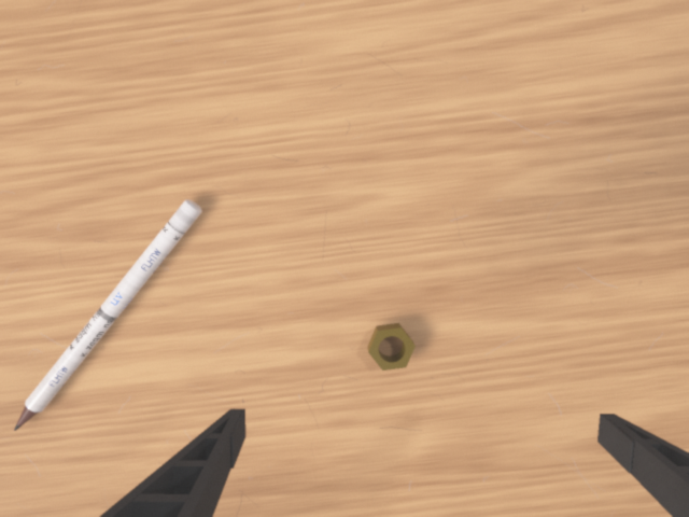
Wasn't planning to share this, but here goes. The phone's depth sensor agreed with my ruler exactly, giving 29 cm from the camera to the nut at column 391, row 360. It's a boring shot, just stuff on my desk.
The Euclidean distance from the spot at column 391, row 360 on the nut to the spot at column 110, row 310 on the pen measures 17 cm.
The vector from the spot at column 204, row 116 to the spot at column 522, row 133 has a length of 18 cm.
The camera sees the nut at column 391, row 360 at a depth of 29 cm.
